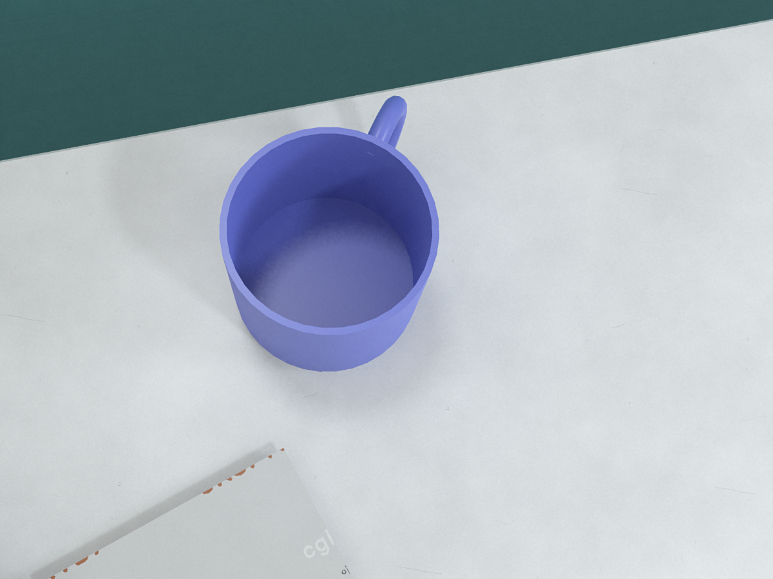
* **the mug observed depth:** 48.2 centimeters
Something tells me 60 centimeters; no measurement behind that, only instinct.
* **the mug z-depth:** 48.2 centimeters
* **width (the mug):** 9.1 centimeters
